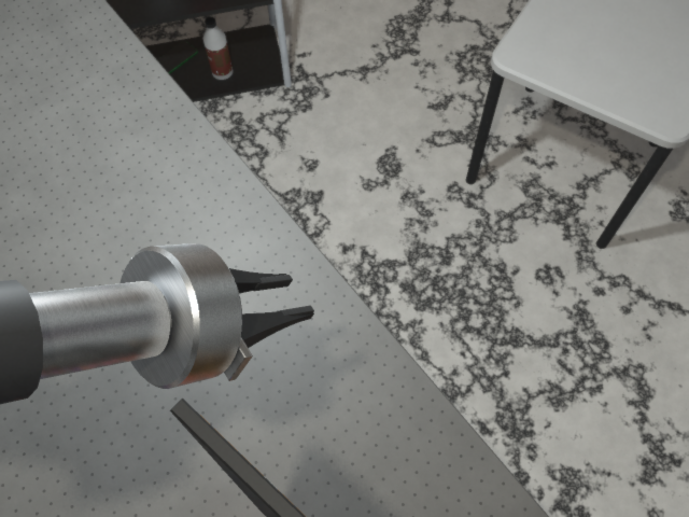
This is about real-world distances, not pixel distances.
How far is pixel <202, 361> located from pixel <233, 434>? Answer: 43.2 centimetres.
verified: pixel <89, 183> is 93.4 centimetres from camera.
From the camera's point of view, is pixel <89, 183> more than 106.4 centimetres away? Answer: No.
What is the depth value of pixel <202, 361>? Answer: 37 centimetres.
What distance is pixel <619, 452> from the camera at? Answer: 154.4 centimetres.
